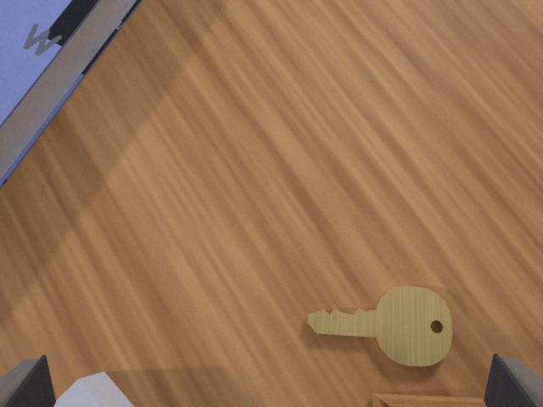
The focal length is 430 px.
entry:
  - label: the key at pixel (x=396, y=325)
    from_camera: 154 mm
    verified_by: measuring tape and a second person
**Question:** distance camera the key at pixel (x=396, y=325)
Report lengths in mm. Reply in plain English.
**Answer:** From what you told me, 154 mm.

